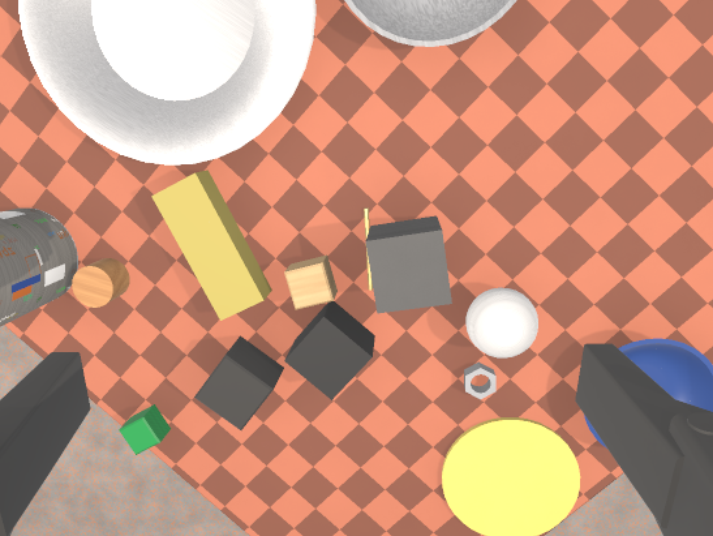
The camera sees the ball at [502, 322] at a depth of 34.6 cm.
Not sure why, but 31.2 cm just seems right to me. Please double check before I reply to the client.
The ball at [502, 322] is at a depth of 34.6 cm.
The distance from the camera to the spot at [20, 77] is 37.5 cm.
